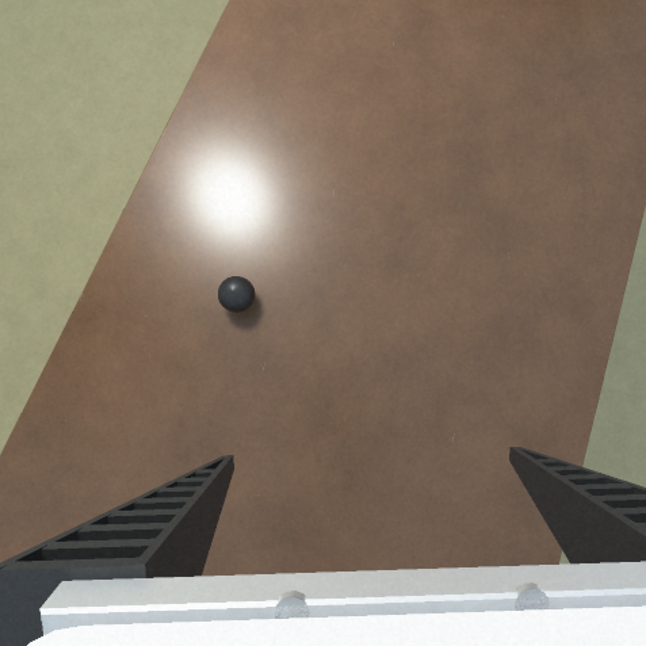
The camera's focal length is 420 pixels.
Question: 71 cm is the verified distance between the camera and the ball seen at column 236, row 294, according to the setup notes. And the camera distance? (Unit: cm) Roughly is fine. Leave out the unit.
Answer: 71

